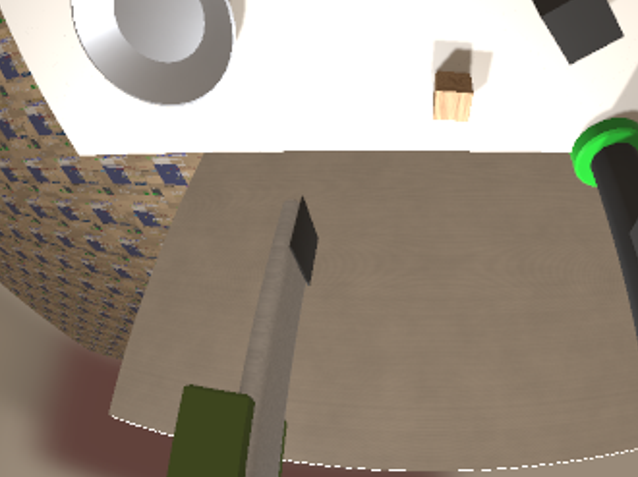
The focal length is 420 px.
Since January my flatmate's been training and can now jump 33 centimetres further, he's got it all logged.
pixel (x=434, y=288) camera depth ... 62 centimetres.
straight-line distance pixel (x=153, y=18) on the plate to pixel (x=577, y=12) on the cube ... 35.9 centimetres.
